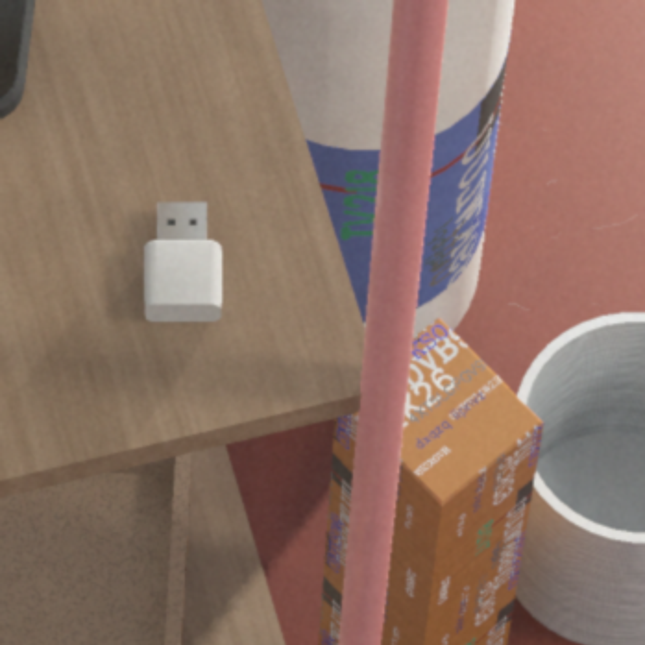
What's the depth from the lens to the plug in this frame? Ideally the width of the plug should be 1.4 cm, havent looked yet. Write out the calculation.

Real span ≈ 1.8 cm
Edges: (145, 261), (220, 261)
Span in the image = 220 − 145 = 75 px
Focal length ≈ 4840 px
Distance from the camera = focal length × real span / span in the image = 4840 × 1.8 / 75 = 116.2 cm
